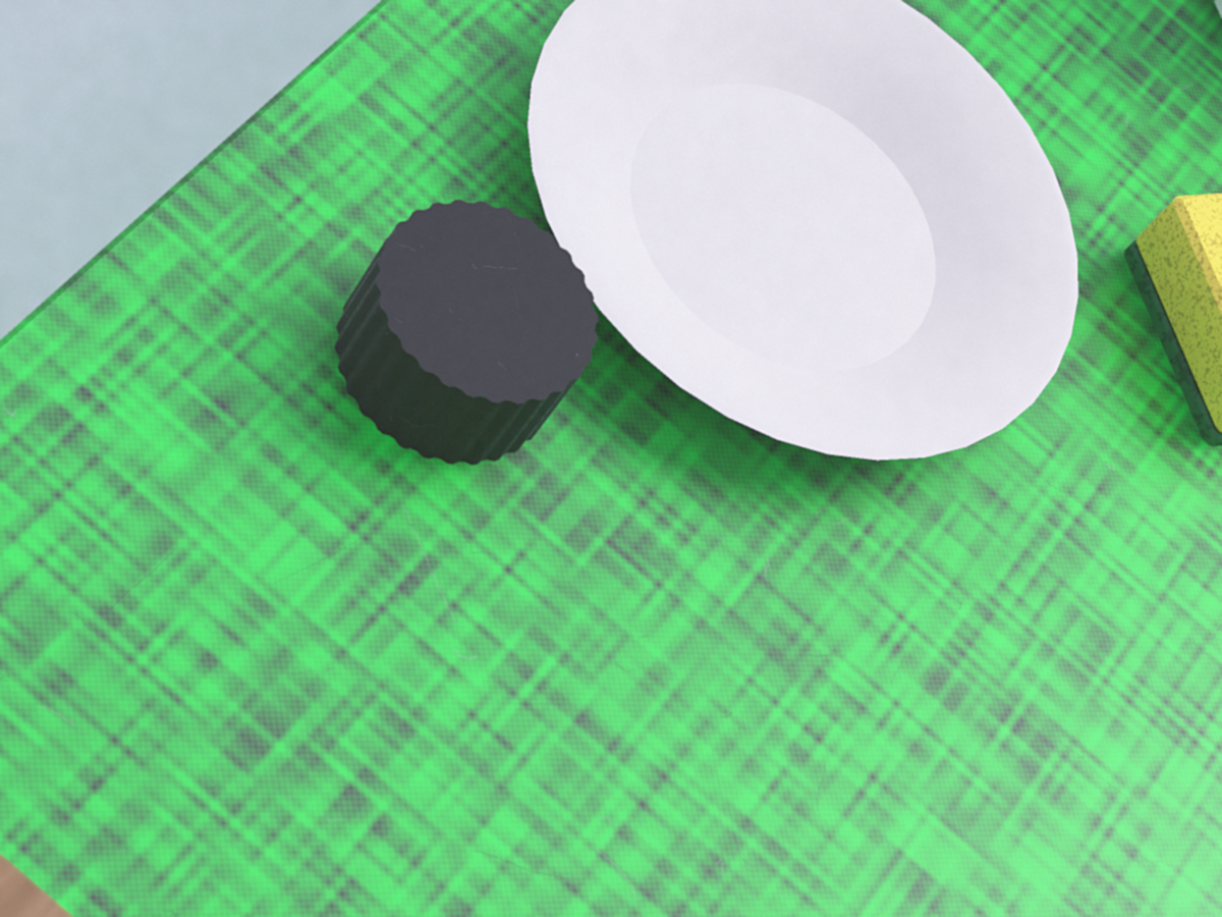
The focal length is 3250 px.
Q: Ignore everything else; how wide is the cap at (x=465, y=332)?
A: 5.6 cm
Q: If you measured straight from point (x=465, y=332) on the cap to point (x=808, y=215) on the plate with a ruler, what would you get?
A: 13.8 cm
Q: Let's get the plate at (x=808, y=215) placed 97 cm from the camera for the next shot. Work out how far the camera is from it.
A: 88.5 cm
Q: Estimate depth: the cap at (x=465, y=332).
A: 78.5 cm
